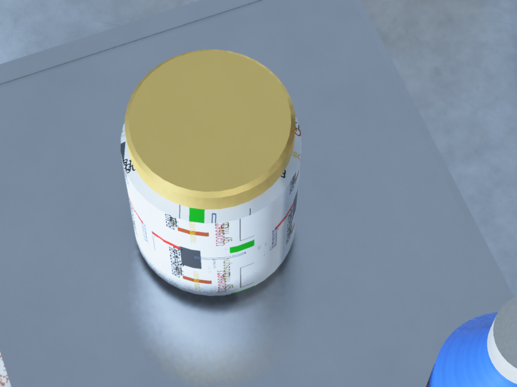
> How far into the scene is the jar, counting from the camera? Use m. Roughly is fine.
about 0.57 meters
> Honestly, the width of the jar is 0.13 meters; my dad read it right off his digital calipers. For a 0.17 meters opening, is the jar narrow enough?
yep
